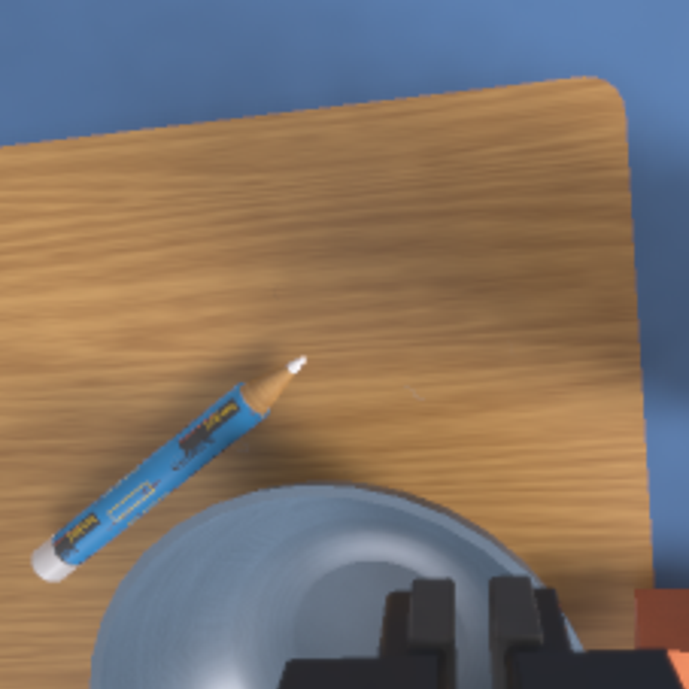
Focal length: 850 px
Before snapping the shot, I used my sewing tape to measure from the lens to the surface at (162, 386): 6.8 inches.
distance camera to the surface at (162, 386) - 6.8 inches
